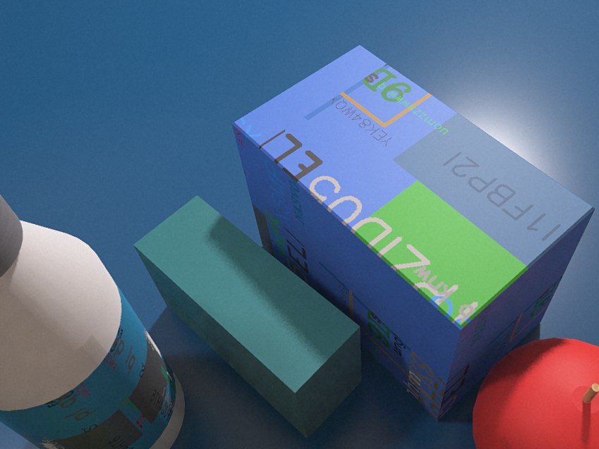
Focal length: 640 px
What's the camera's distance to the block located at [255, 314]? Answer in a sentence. Along the camera's viewing axis, the block located at [255, 314] is 0.228 m out.
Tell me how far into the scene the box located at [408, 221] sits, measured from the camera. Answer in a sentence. The distance from the camera to the box located at [408, 221] is 0.208 m.
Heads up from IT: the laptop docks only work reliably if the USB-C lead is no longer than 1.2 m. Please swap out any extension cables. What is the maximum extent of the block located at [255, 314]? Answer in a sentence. The longest visible dimension of the block located at [255, 314] is 0.101 m.
